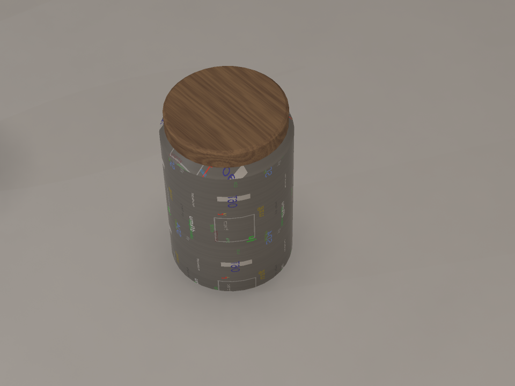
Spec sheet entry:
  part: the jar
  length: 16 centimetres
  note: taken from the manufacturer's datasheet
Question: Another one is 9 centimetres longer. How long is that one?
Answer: 25 centimetres

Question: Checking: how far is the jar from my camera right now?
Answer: 74.1 centimetres

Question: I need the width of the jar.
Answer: 8.5 centimetres

